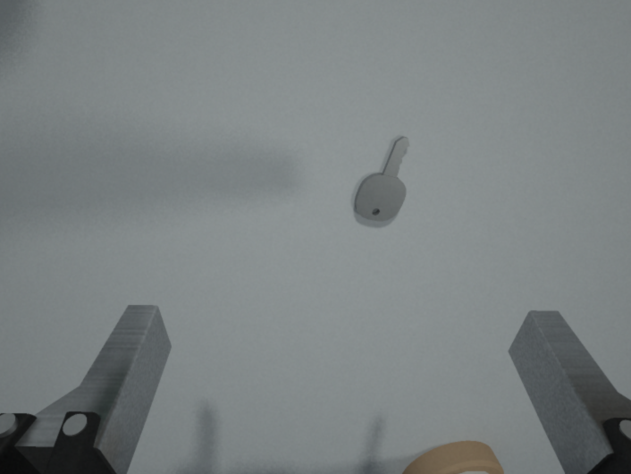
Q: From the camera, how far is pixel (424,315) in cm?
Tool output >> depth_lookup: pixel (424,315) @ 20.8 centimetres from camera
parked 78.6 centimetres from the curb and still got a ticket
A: 20.8 centimetres
